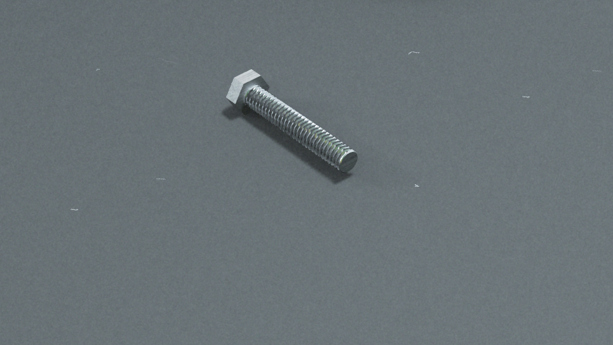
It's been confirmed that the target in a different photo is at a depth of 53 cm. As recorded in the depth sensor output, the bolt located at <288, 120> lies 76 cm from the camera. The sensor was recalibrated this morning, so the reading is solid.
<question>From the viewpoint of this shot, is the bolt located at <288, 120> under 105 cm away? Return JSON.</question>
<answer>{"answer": true}</answer>
